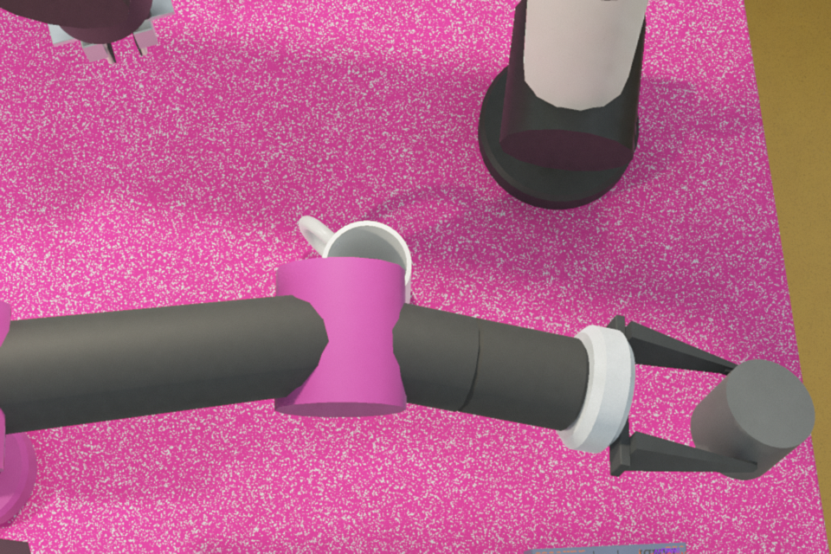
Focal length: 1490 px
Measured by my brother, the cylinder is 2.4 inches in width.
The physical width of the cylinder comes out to 2.4 inches.
